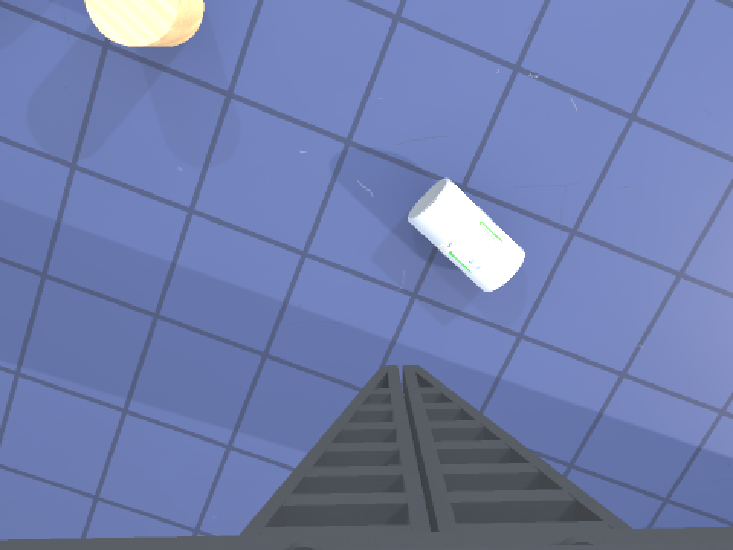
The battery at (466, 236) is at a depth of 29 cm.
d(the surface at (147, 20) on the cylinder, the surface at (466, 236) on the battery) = 14.7 cm
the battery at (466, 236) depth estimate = 29 cm
